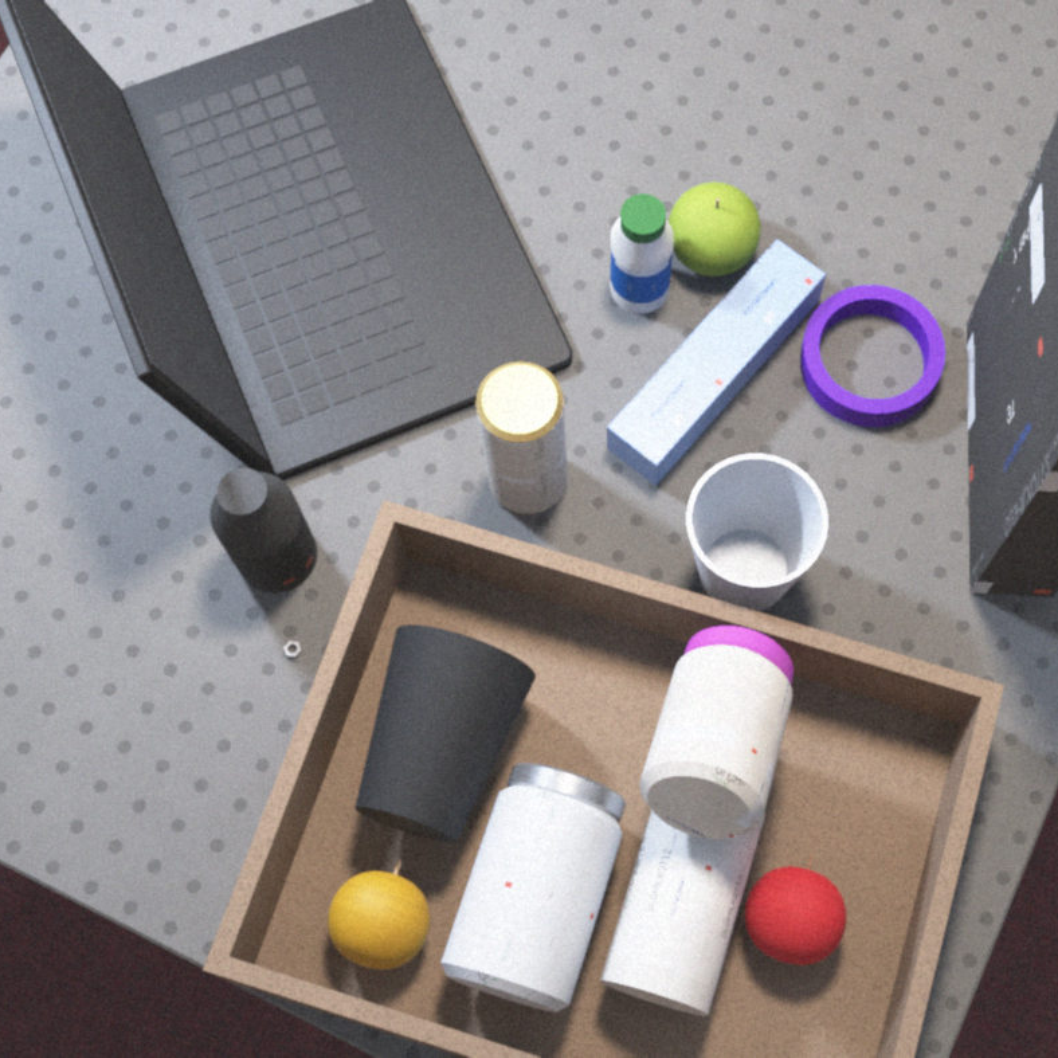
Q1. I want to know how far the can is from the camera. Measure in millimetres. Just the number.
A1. 1034

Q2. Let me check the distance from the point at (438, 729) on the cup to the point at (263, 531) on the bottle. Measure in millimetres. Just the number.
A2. 164

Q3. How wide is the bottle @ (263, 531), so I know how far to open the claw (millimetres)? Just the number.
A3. 52

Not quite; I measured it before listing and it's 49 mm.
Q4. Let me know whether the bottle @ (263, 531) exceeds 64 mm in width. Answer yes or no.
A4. No.

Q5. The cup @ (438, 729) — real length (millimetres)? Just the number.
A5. 113

